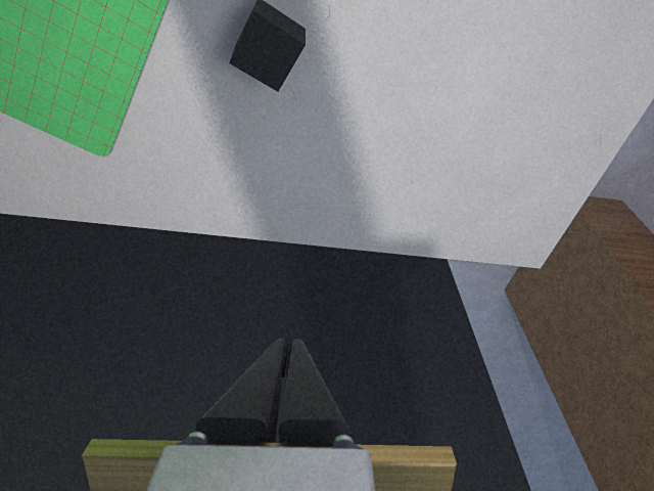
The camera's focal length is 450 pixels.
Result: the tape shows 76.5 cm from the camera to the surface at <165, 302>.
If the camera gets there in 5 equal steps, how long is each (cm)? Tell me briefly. It works out to 15.3 cm.
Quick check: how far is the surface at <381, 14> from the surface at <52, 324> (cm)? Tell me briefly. I get 64.8 cm.
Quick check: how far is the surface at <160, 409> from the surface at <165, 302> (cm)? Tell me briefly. It comes to 19.8 cm.
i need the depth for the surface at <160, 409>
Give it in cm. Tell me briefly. The camera is 62.4 cm from the surface at <160, 409>.
